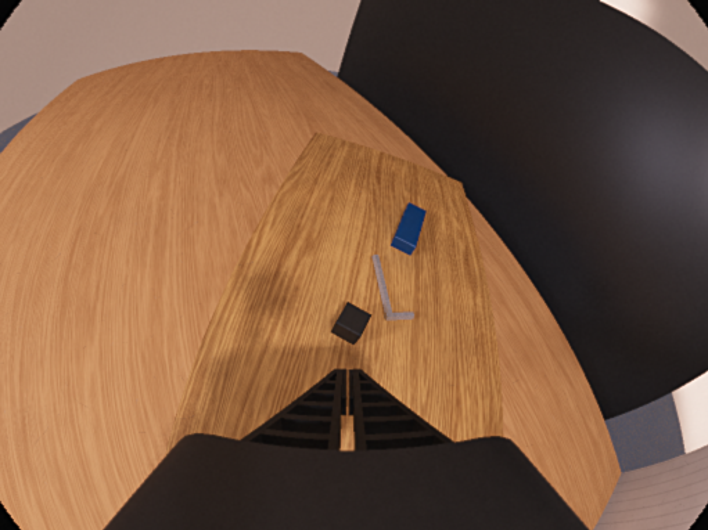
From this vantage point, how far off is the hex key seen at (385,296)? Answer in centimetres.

27.3

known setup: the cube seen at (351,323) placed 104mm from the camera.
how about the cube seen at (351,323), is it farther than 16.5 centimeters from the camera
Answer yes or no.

no

